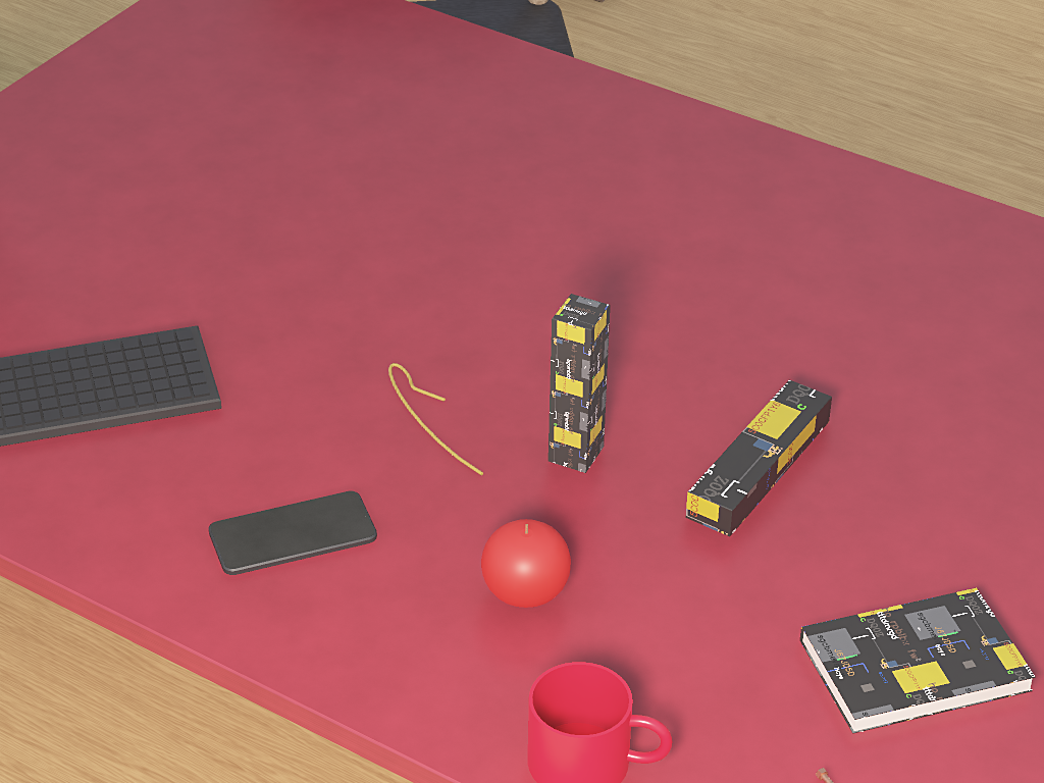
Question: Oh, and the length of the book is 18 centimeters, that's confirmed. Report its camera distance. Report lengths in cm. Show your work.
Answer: Real span = 18.0 cm, as given
Opposite edges: (823, 681), (1008, 637)
Apparent span = √((1008 - 823)² + (681 - 637)²) = 190 px
Focal length ≈ 2390 px
Depth = focal length · real span / apparent span = 2390 · 18.0 / 190 = 226.4 cm
